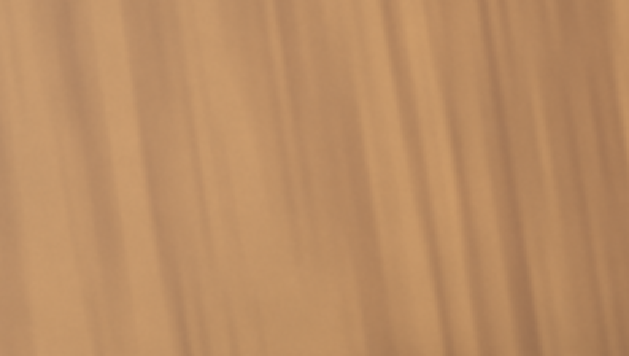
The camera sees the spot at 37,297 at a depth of 15.9 centimeters.
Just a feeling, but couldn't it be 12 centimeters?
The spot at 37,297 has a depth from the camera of 15.9 centimeters.
